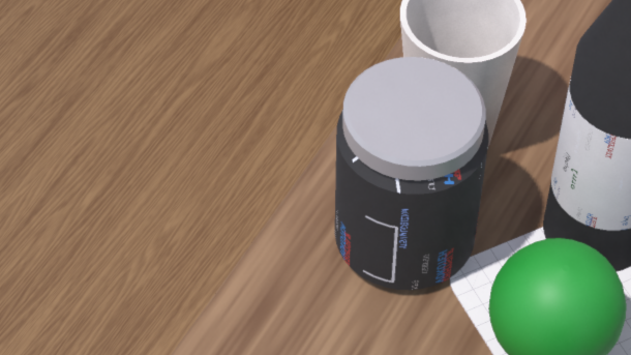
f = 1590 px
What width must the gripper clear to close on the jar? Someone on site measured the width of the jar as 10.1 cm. From what you told me, 10.1 cm.
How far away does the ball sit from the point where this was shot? 106.5 cm from the camera.
